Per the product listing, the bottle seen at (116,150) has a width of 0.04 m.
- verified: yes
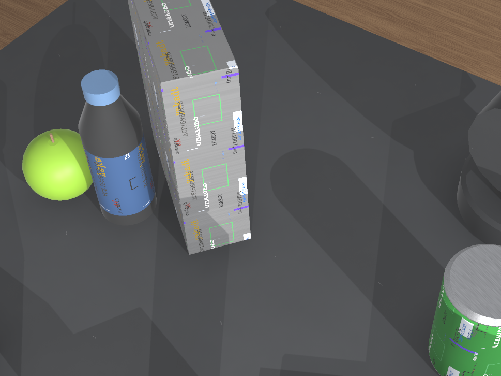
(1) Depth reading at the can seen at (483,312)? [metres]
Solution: 0.48 m
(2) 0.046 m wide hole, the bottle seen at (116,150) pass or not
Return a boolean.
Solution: true
